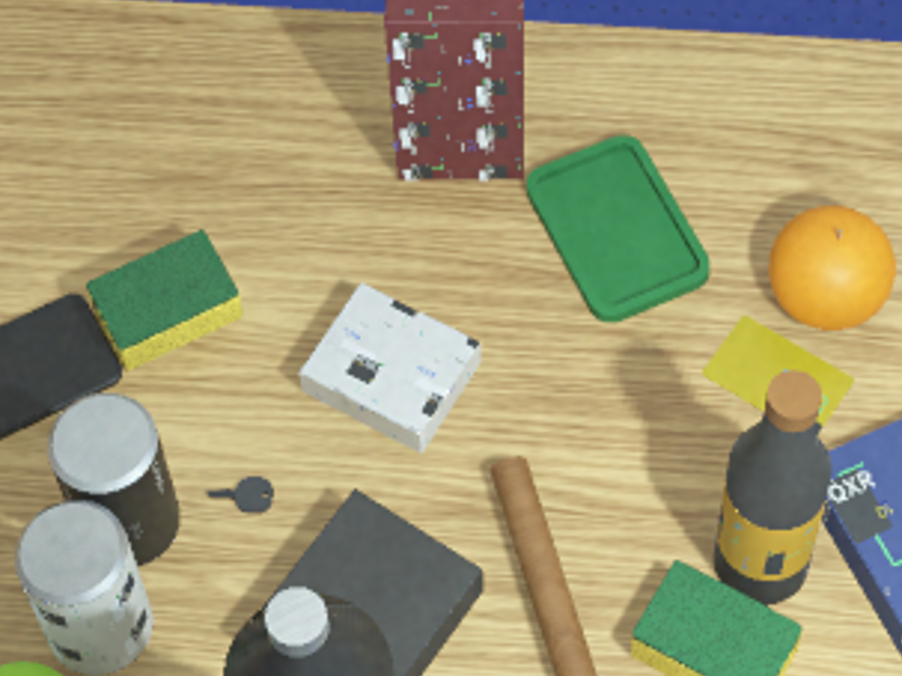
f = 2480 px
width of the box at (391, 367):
9 cm
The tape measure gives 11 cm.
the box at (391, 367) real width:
11 cm
